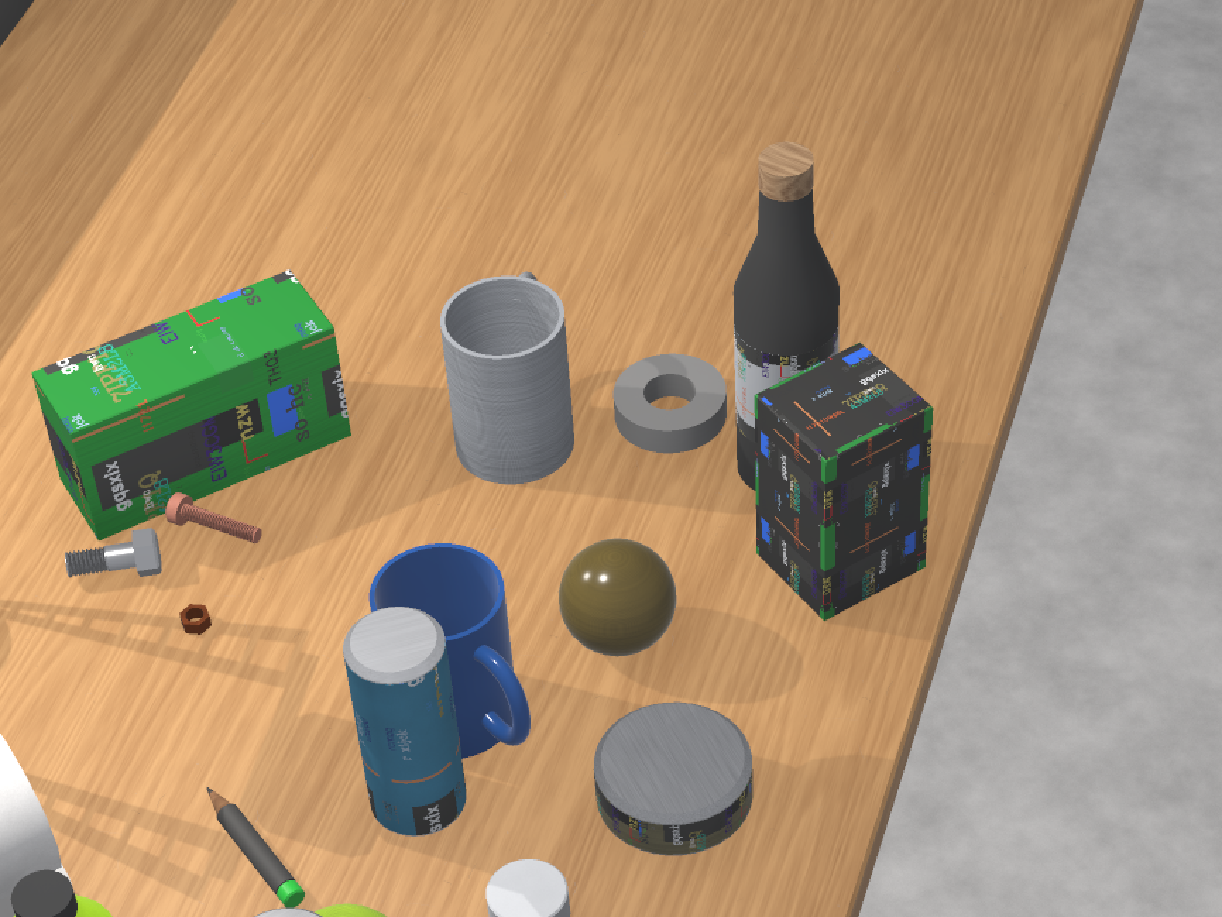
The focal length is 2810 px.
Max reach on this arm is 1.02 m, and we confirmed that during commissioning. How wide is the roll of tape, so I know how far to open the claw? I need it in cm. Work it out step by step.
Depth ≈ 171.3 cm
Endpoints: (614, 403), (726, 403)
Size in the image = 726 − 614 = 112 px
Actual size = depth × size in the image / focal length = 171.3 × 112 / 2810 = 6.8 cm
